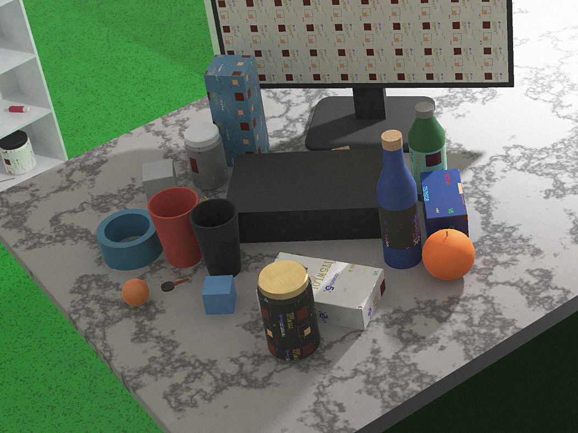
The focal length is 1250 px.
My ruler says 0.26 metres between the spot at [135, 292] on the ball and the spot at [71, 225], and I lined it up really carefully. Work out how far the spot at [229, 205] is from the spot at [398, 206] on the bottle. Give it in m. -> Approximately 0.25 metres.
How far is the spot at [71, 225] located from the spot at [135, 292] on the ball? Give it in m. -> 0.26 metres.
